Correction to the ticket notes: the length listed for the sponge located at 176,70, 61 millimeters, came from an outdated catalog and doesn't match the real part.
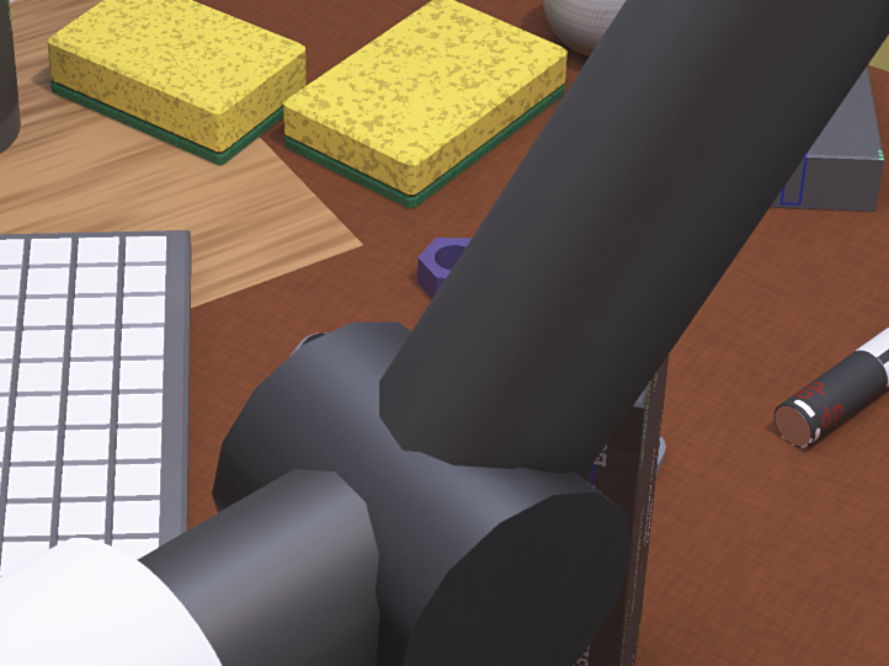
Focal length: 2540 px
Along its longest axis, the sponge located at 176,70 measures 104 millimeters.
